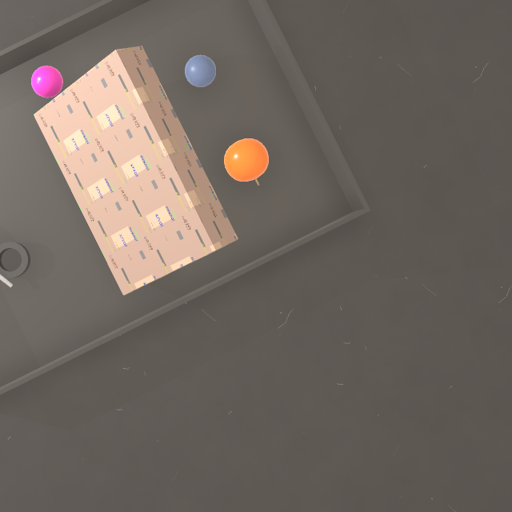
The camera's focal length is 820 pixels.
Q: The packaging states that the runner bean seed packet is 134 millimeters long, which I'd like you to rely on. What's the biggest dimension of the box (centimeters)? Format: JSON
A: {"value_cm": 27}
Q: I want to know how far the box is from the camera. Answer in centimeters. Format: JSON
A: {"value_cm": 102.2}
